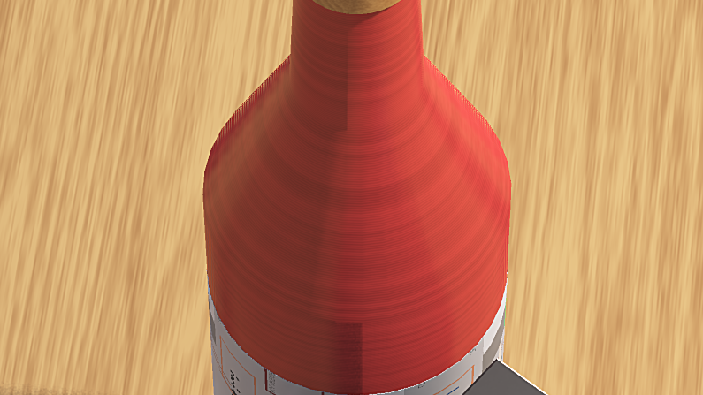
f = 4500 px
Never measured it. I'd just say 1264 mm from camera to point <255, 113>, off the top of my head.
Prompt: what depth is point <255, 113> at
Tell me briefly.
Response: It's 1081 mm away.

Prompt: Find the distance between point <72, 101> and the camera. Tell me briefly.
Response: Close to 1343 mm.

